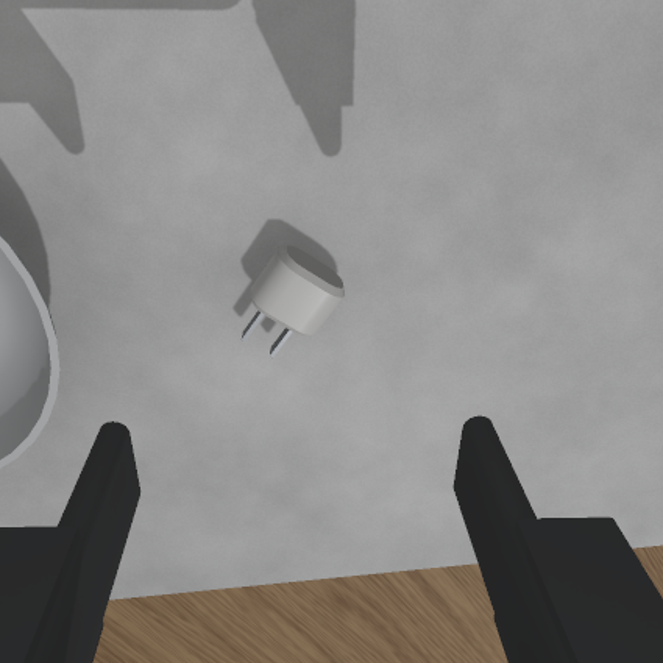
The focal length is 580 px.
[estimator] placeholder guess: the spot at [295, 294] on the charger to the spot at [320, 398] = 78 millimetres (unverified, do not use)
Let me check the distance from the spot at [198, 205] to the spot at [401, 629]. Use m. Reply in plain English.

About 0.255 m apart.

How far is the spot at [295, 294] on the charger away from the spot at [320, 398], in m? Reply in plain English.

Somewhere around 0.063 m.

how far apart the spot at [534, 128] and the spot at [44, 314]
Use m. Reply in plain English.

Roughly 0.176 m.

